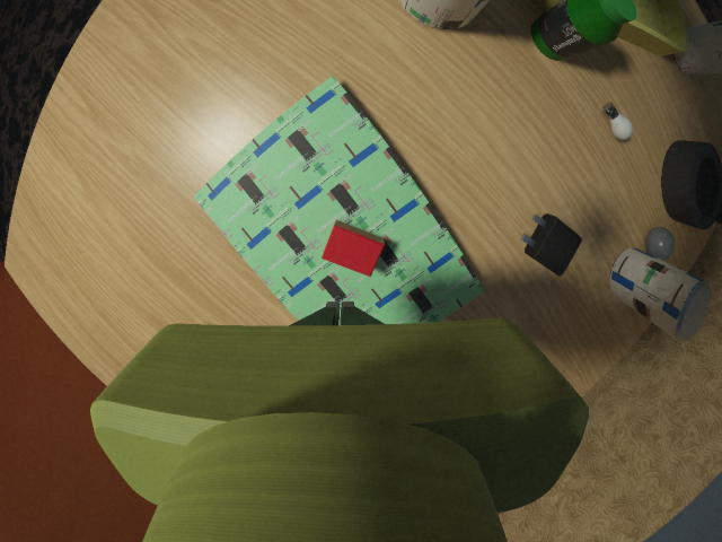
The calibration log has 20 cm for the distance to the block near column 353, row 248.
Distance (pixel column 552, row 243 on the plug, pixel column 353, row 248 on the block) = 15.3 cm
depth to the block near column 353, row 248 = 20 cm
